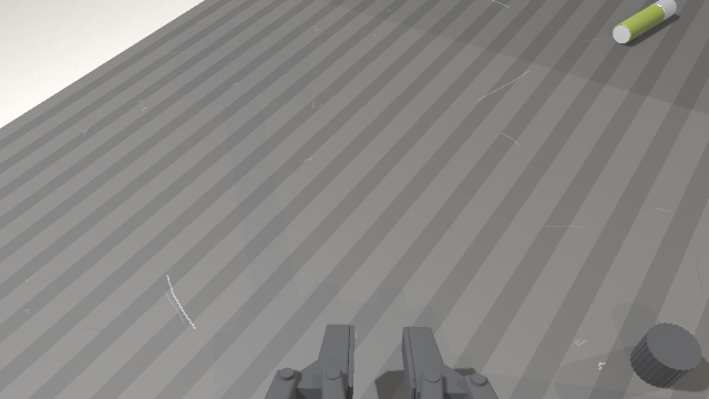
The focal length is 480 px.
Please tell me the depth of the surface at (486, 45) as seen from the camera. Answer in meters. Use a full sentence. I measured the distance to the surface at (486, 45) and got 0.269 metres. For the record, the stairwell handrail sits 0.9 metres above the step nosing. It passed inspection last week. In camera coordinates, the surface at (486, 45) has a depth of 0.269 metres.
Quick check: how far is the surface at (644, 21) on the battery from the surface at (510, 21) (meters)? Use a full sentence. A string stretched from the surface at (644, 21) on the battery to the surface at (510, 21) would measure 0.069 metres.
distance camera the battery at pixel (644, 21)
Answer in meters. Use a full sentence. Relative to the camera, the battery at pixel (644, 21) sits at a depth of 0.25 metres.
